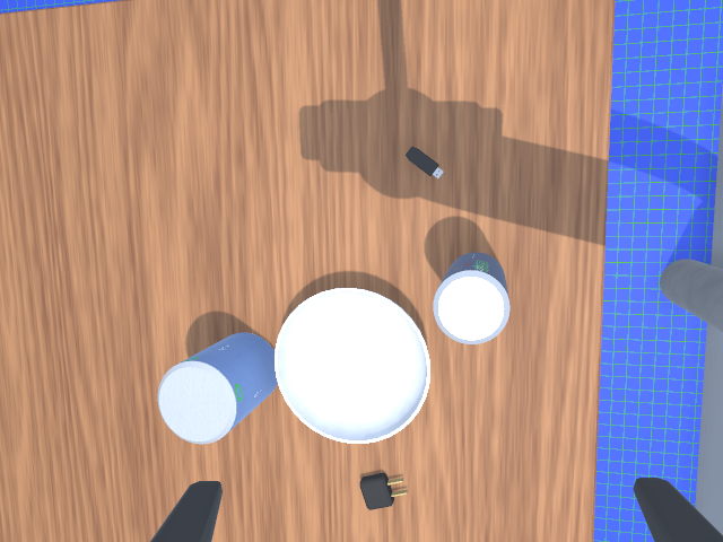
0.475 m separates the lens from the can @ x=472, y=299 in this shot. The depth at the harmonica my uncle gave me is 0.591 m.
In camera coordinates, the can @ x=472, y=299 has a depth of 0.475 m.
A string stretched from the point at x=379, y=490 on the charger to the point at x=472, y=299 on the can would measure 0.32 m.
